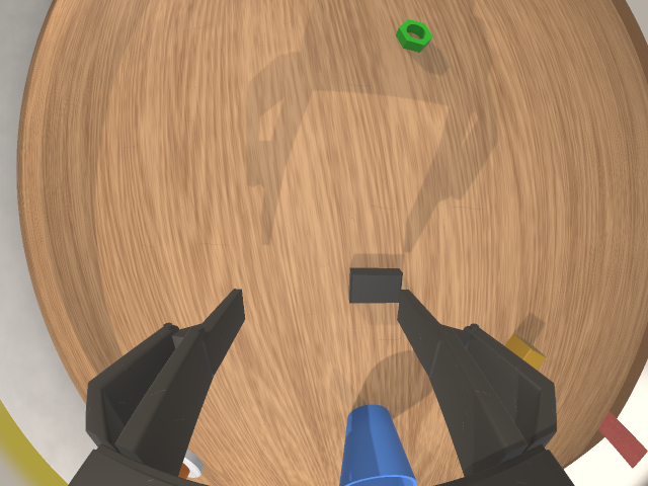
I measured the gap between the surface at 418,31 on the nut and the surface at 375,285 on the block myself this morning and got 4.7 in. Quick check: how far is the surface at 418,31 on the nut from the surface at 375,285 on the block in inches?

4.7 in

